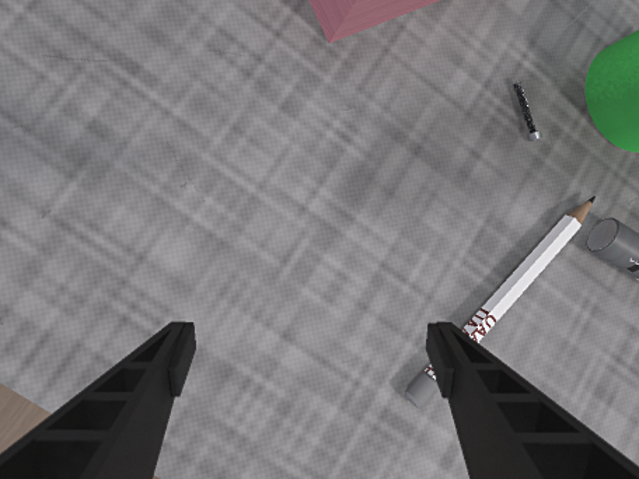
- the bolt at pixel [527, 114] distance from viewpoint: 20 cm
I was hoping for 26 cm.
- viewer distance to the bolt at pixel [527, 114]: 20 cm
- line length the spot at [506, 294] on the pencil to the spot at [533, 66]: 9 cm
